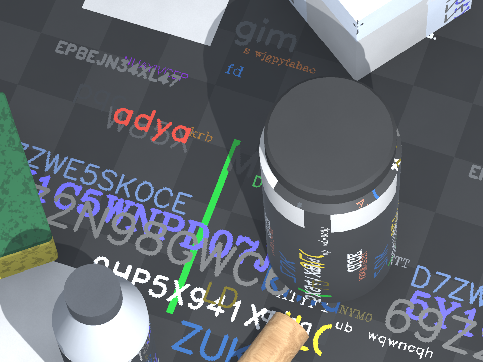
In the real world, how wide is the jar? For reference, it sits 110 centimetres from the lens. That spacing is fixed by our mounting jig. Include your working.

Distance = 110.0 cm (your figure)
Endpoints: (263, 194), (399, 183)
Size in the image = √((399 - 263)² + (194 - 183)²) = 136 px
Focal length ≈ 2100 px
True size = distance · size in the image / focal length = 110.0 · 136 / 2100 = 7.1 cm
